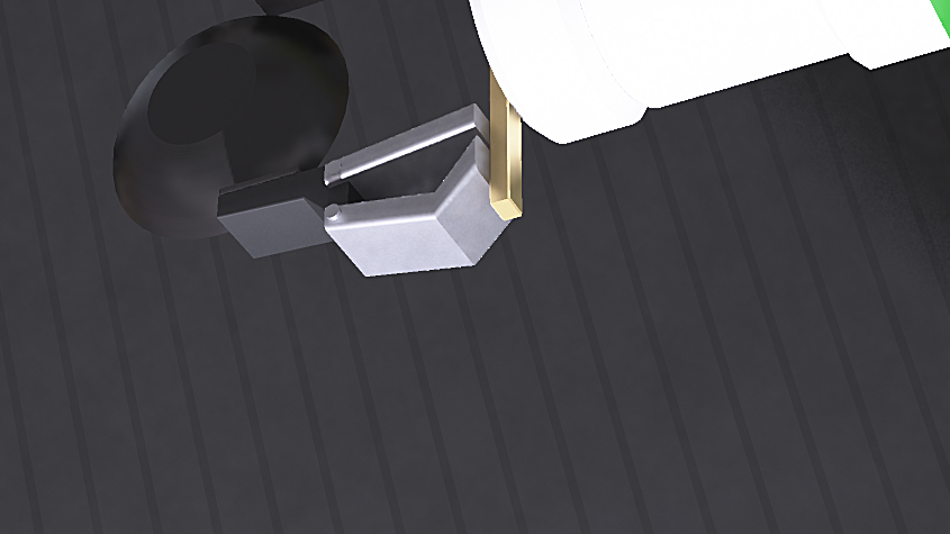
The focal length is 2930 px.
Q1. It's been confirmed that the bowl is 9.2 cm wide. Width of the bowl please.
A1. 9.2 cm

